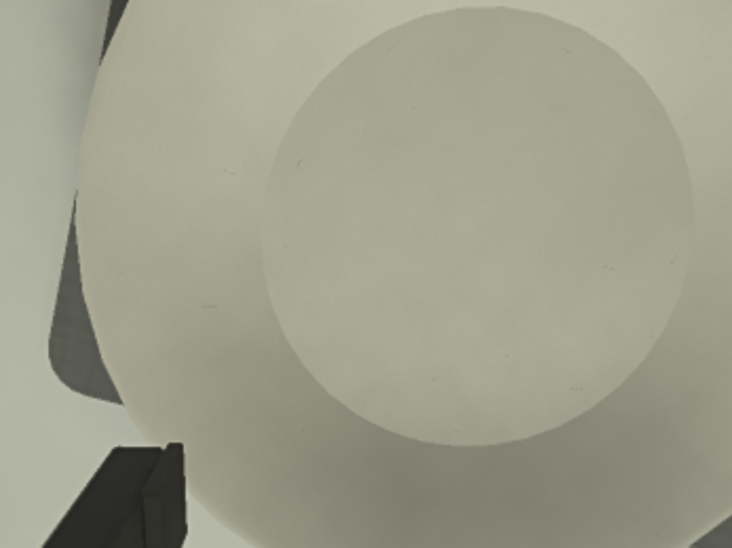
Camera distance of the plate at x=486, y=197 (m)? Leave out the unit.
0.235
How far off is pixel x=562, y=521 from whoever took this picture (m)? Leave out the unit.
0.239
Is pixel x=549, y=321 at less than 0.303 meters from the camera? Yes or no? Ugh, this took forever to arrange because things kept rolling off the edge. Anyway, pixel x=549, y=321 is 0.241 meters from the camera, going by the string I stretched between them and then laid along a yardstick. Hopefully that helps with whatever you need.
Yes
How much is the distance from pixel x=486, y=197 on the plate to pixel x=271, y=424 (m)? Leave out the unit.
0.092
